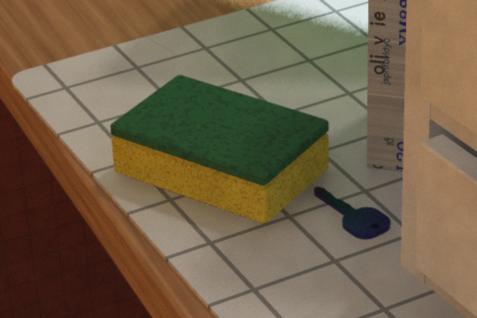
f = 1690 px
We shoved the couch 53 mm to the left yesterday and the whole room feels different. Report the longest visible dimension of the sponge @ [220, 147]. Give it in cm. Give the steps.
Depth ≈ 78.8 cm
Endpoints: (120, 117), (316, 178)
Span in pixels = √((316 − 120)² + (178 − 117)²) = 205 px
Physical span = depth × span in pixels ÷ focal length = 78.8 × 205 ÷ 1690 = 9.6 cm
